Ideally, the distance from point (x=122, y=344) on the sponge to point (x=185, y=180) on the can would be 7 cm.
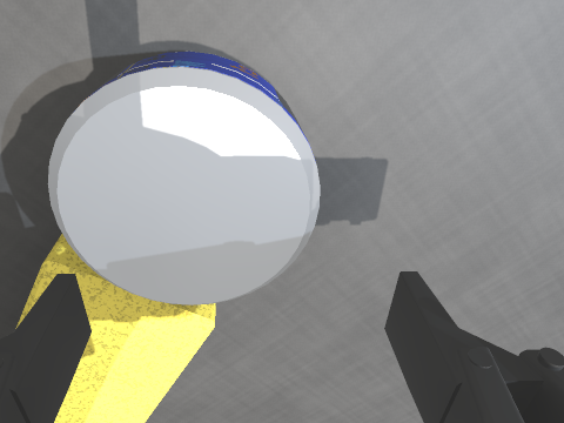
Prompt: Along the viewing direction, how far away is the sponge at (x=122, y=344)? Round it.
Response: Around 15 cm

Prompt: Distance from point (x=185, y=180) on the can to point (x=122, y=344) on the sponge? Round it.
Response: Around 8 cm

